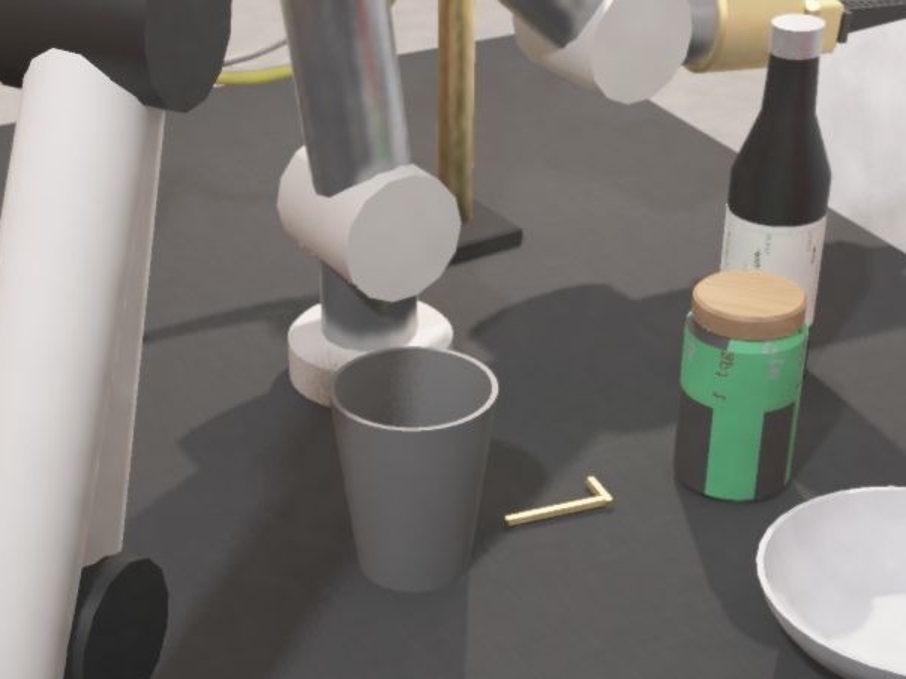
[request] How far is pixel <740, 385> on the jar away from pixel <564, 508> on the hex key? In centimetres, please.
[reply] 12.1 centimeters
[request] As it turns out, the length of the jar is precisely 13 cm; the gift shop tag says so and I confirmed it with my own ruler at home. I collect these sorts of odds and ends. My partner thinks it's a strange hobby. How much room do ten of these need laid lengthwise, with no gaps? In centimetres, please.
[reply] 130 centimeters
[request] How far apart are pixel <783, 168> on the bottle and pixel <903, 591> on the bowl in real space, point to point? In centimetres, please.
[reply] 26.6 centimeters
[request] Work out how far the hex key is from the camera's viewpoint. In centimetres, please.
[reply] 98.5 centimeters
